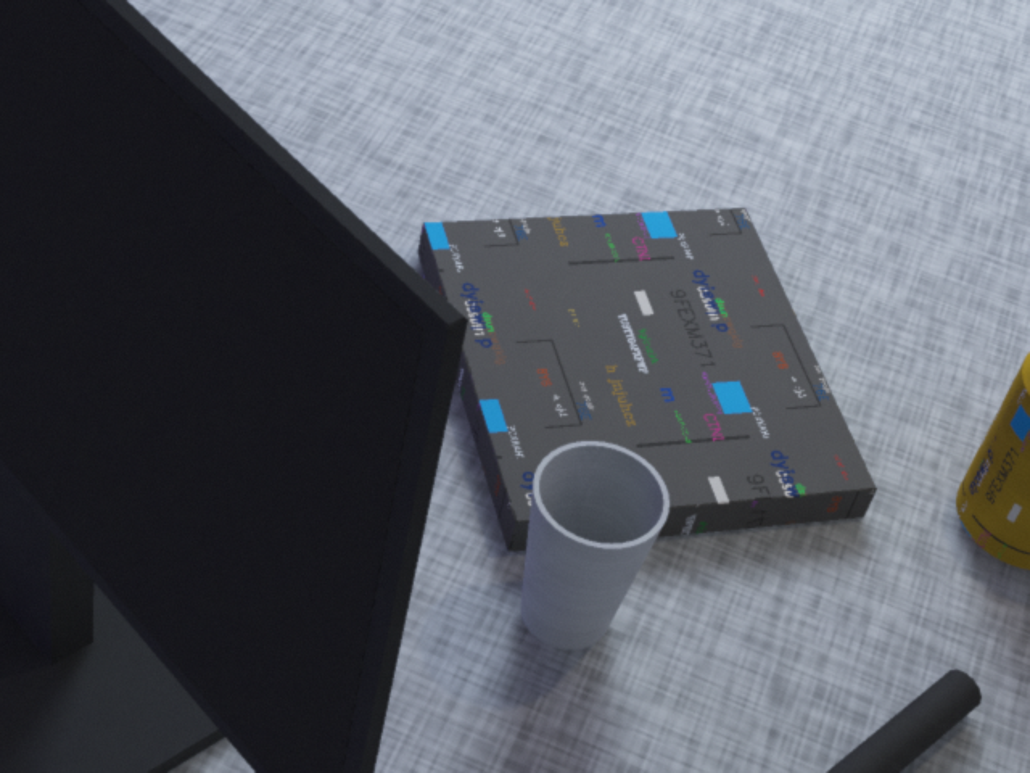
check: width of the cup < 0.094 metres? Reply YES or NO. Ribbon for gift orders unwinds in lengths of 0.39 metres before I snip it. YES.
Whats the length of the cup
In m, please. 0.116 metres.
